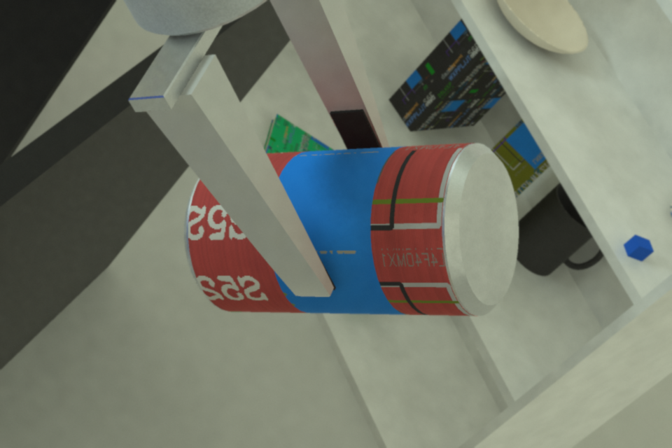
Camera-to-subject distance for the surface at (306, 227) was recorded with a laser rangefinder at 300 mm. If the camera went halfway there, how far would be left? That comes to 150 mm.
